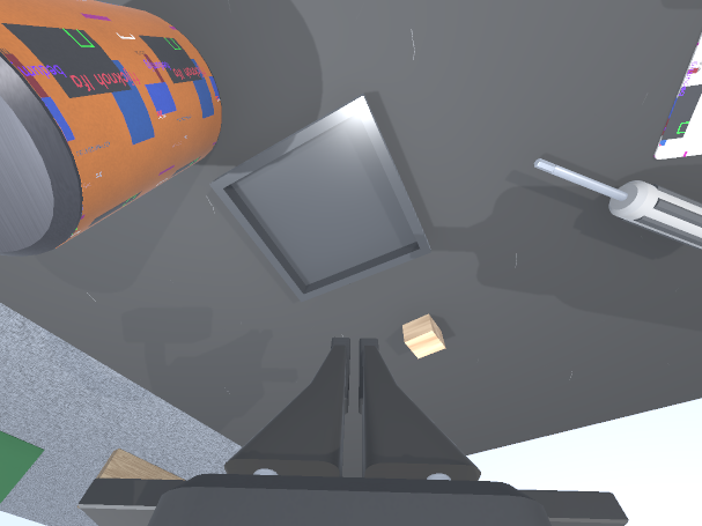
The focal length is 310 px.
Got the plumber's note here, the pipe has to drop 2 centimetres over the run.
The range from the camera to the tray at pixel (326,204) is 20 centimetres.
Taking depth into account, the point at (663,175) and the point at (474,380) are 21 centimetres apart.
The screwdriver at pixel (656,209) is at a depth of 17 centimetres.
